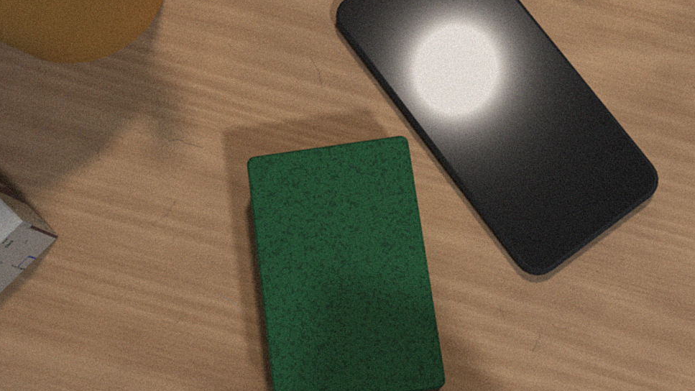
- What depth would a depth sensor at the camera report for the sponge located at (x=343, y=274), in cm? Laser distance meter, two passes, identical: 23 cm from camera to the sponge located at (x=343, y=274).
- 23 cm
